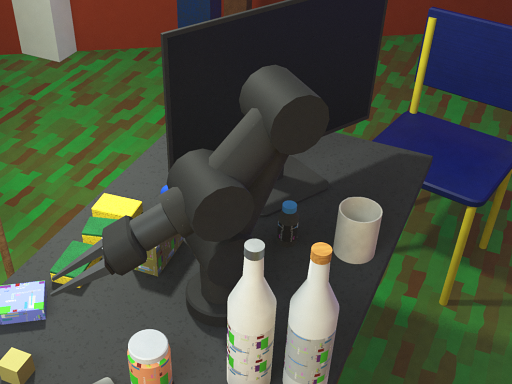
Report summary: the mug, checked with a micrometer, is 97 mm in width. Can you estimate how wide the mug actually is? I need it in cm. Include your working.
Real span = 9.7 cm (your figure)
So the width is 9.7 cm.
